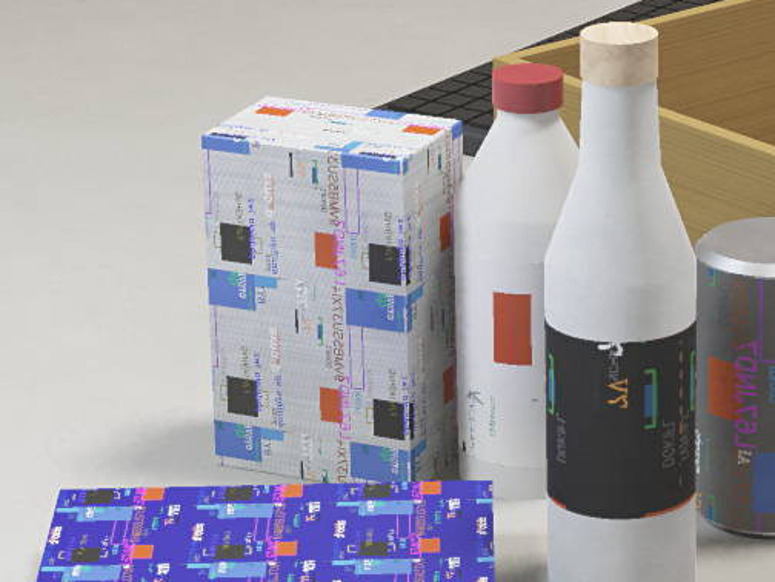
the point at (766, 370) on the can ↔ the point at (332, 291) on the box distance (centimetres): 19
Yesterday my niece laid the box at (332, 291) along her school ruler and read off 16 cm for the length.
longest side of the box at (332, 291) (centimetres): 16
